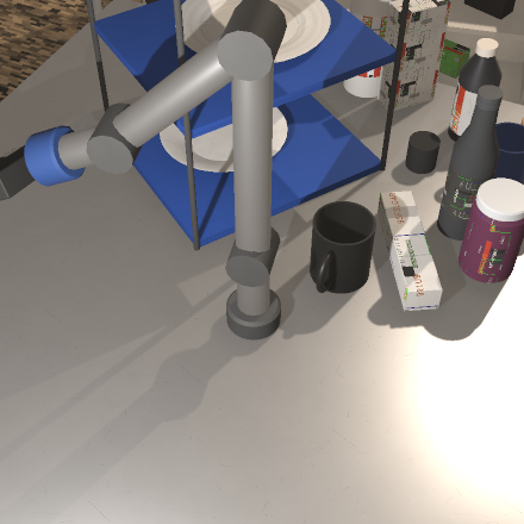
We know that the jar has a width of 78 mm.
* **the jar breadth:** 78 mm
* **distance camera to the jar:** 1191 mm
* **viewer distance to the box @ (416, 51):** 1469 mm
